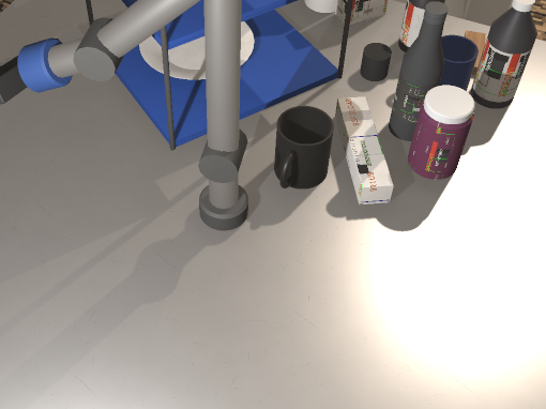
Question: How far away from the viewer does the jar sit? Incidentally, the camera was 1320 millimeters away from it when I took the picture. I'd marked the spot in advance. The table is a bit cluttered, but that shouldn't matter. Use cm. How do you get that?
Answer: Depth ≈ 132.0 cm (given)
Answer: 132.0 cm
